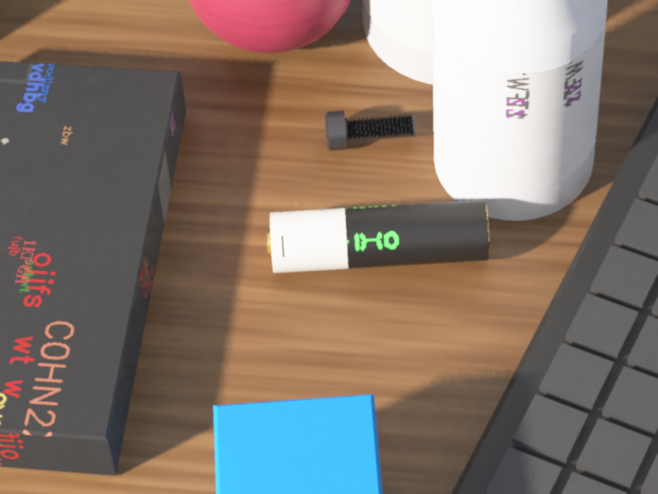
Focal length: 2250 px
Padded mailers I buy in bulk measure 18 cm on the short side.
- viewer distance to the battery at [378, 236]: 66.8 cm
